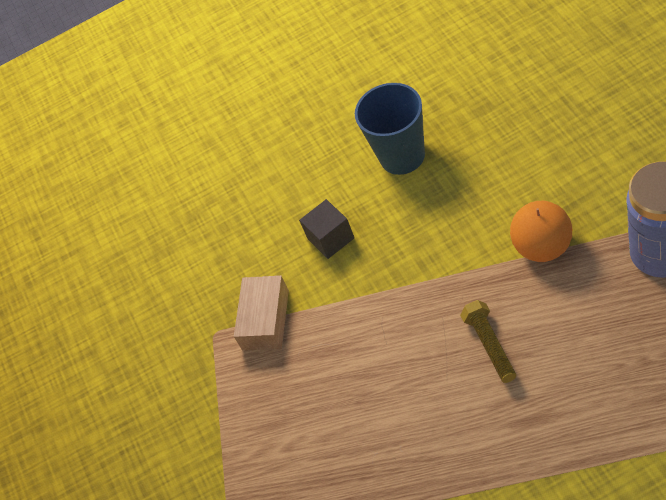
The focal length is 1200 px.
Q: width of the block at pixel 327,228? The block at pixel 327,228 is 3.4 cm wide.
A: 3.4 cm
